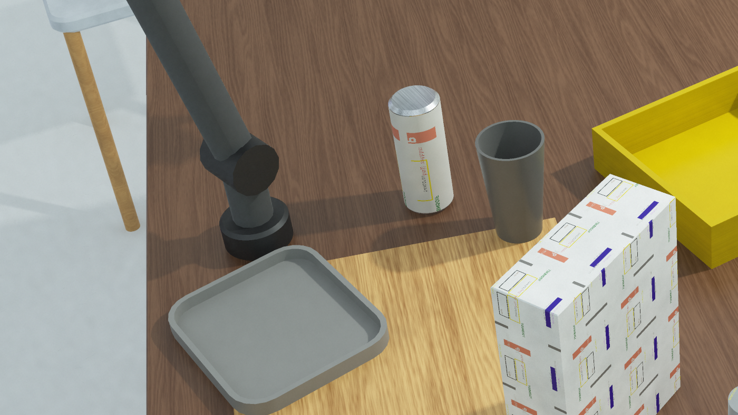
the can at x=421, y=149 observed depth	149.7 cm
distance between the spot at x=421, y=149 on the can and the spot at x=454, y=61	31.3 cm
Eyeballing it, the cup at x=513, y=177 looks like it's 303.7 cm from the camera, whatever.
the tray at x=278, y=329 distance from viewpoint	144 cm
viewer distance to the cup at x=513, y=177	143.2 cm
